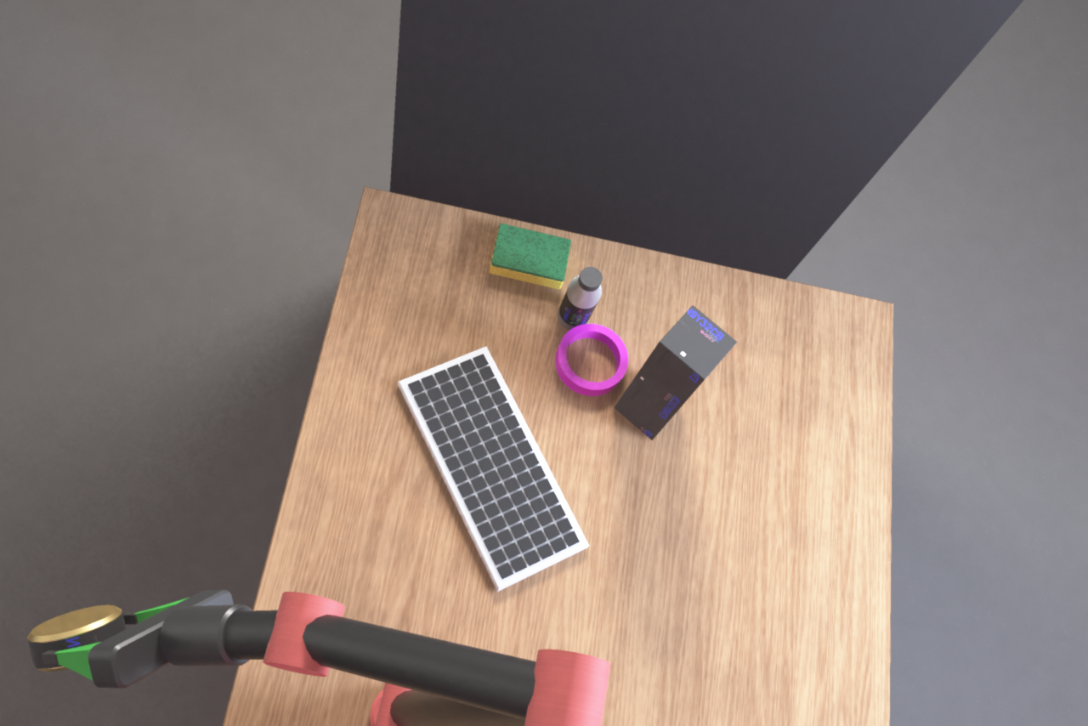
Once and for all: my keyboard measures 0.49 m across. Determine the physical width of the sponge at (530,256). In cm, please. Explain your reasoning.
Depth: about 142.2 cm
Edge pixels: (525, 280), (536, 231)
Apparent size = sqrt((536 - 525)^2 + (280 - 231)^2) = 50 px
Focal length: about 1010 px
Physical size = depth * apparent size / focal length = 142.2 * 50 / 1010 = 7.0 cm
